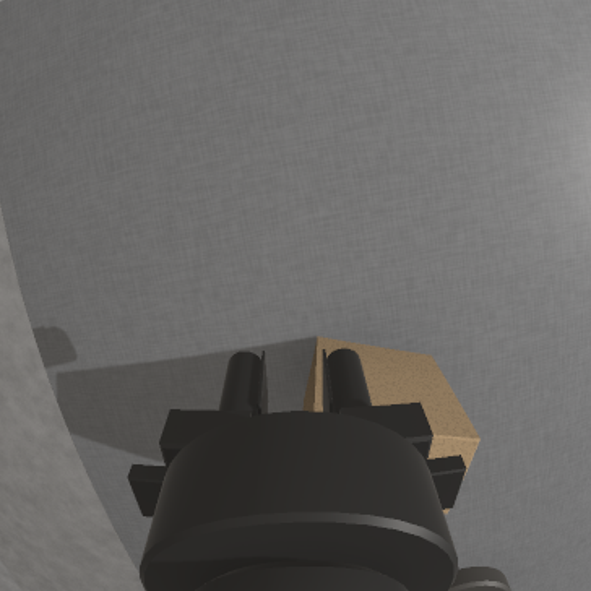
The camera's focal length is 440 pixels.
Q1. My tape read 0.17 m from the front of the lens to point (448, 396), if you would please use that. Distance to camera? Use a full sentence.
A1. Point (448, 396) sits 0.17 m from the camera.

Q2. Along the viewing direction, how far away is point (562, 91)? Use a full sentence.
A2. Seen from the camera, point (562, 91) lies at a depth of 0.178 m.

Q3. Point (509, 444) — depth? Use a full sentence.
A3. In camera coordinates, point (509, 444) has a depth of 0.228 m.

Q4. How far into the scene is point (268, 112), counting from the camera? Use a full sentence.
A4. Point (268, 112) is at a depth of 0.191 m.

